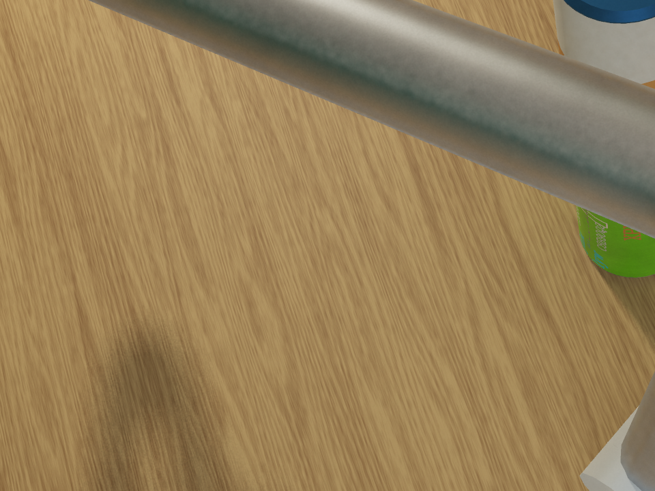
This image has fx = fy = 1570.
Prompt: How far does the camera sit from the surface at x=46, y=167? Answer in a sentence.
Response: The surface at x=46, y=167 sits about 1185 millimeters away.

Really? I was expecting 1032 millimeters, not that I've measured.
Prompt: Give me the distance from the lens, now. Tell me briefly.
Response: Maybe 1185 millimeters.

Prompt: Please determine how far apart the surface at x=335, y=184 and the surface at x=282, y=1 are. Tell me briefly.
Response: Straight line: 568 millimeters.

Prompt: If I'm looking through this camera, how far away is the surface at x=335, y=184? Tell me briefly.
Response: Approximately 1132 millimeters.

